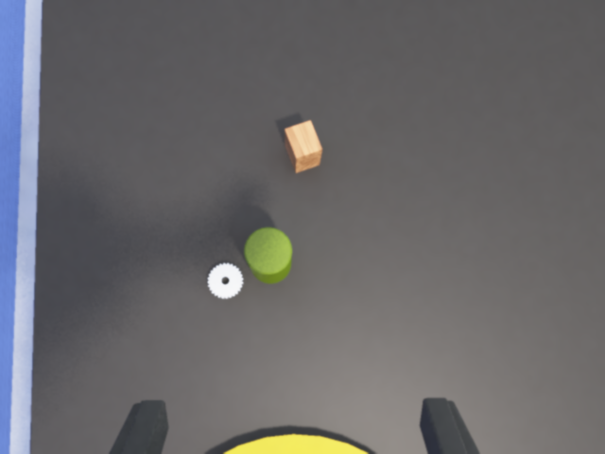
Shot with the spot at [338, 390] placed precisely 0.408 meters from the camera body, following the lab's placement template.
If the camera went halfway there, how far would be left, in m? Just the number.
0.204
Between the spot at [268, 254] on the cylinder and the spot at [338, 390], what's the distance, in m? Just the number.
0.132
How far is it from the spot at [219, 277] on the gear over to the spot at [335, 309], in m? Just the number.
0.102
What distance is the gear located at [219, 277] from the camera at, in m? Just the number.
0.417
